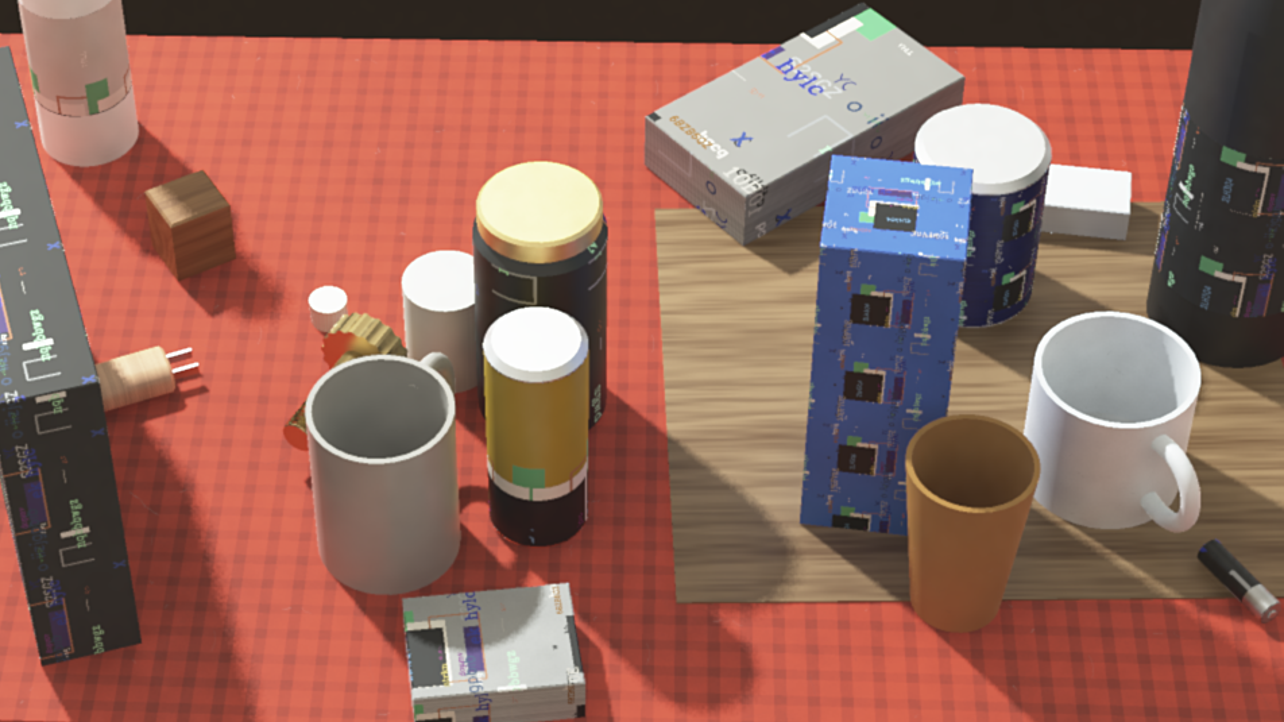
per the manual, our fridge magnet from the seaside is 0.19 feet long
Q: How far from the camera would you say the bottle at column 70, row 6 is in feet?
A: 5.7 feet
